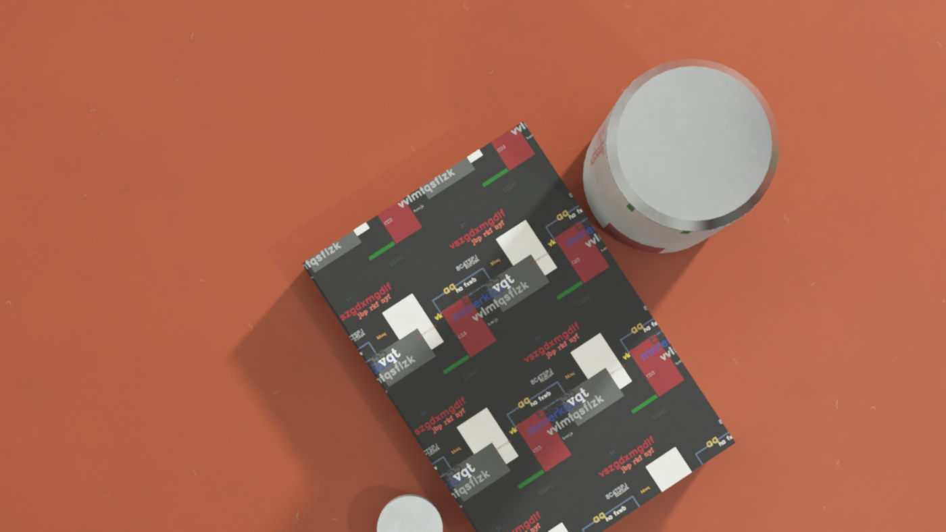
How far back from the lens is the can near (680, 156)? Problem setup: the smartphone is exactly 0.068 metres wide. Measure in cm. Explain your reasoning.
Physical size ≈ 7.3 cm
Endpoints: (611, 111), (753, 206)
Size in pixels = √((753 - 611)² + (206 - 111)²) = 171 px
Focal length ≈ 1760 px
Distance = focal length · physical size / size in pixels = 1760 · 7.3 / 171 = 75.1 cm
